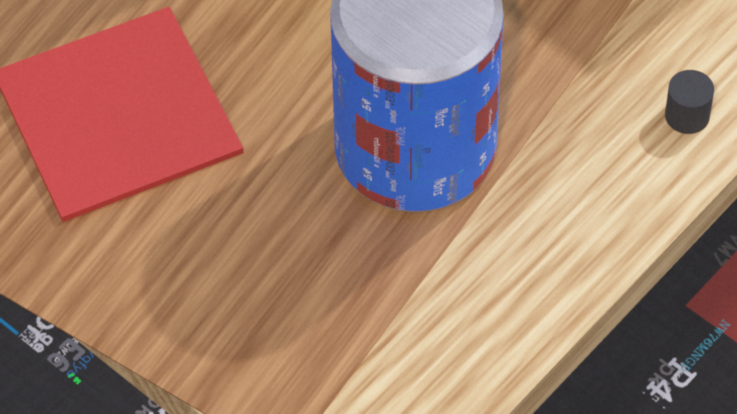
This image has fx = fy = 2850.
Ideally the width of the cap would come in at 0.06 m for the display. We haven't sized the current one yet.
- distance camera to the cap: 1.3 m
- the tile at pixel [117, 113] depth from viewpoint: 1.31 m
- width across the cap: 0.02 m
